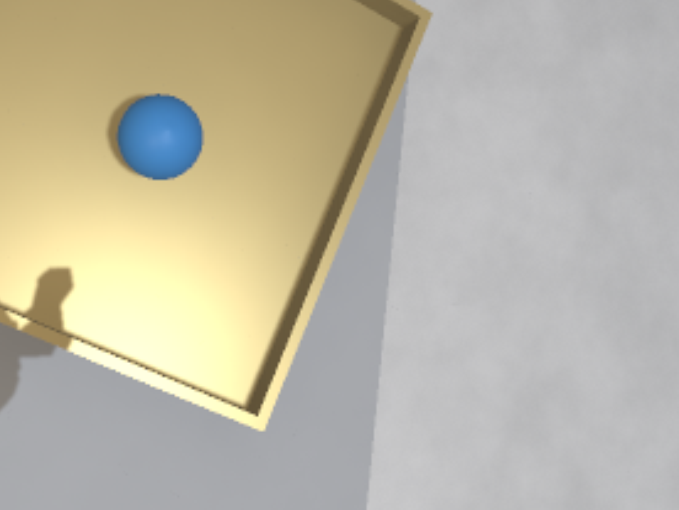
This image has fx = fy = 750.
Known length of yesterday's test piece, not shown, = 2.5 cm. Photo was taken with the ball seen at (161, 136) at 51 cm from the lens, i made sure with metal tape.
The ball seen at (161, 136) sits 51 cm from the camera.
